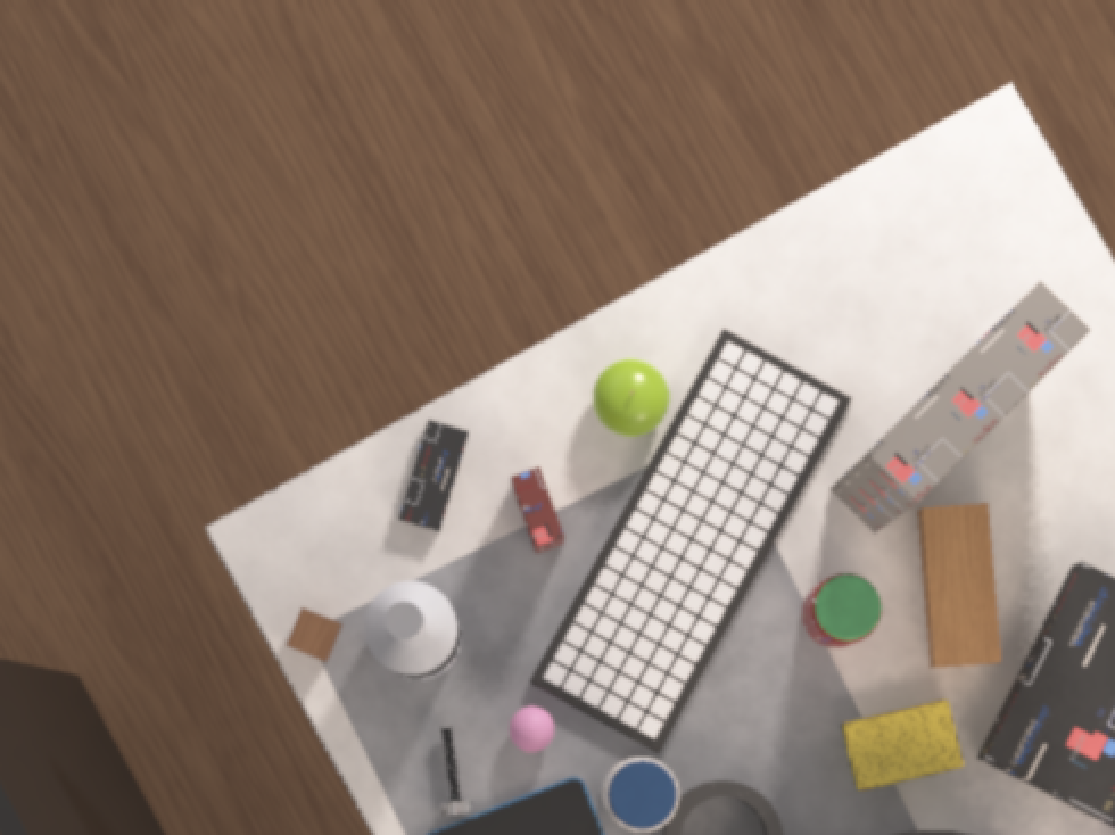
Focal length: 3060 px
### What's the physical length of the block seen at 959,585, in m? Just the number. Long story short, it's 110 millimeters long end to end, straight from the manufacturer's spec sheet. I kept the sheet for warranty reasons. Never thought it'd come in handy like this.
0.11

